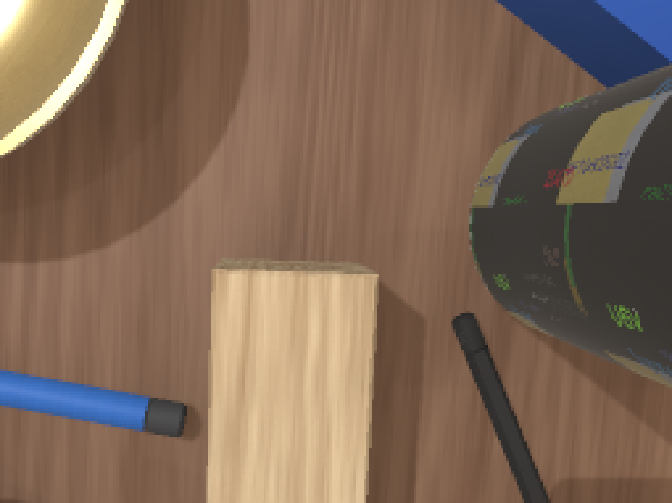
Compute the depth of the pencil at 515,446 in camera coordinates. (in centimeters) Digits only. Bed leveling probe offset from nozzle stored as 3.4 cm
20.2
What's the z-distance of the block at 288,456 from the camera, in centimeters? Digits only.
16.2
